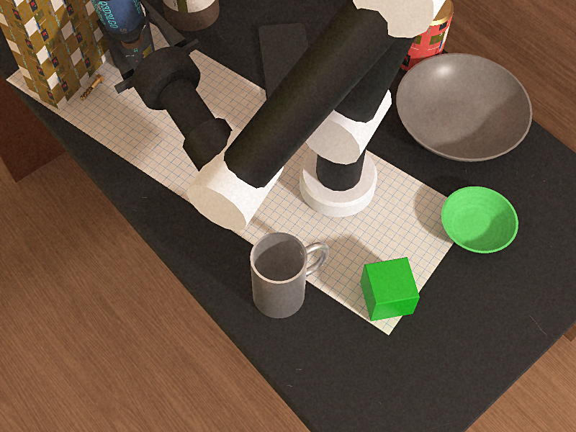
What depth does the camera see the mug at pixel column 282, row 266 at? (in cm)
about 93.6 centimeters
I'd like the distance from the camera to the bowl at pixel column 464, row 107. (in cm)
about 108.8 centimeters
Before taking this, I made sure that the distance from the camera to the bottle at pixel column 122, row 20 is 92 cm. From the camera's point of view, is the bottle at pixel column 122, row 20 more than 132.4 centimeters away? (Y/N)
N
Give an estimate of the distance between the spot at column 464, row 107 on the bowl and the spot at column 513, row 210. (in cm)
about 19.4 centimeters
